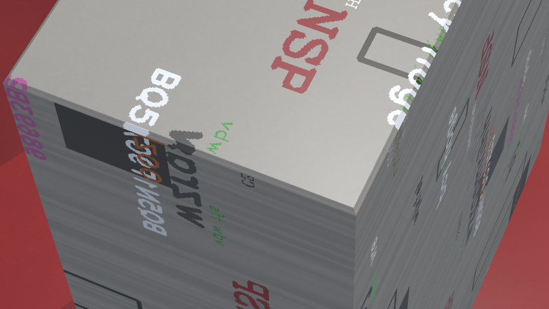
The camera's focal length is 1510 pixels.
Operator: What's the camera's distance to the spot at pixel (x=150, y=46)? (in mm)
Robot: 251 mm
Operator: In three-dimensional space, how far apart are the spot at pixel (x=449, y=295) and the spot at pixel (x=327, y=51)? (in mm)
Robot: 157 mm
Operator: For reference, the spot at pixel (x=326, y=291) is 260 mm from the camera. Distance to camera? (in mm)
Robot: 260 mm
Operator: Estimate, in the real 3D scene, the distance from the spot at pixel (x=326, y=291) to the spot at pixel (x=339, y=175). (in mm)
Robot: 31 mm
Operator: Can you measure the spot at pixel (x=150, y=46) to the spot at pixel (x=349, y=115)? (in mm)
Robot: 36 mm
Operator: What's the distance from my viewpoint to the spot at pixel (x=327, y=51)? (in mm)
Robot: 250 mm
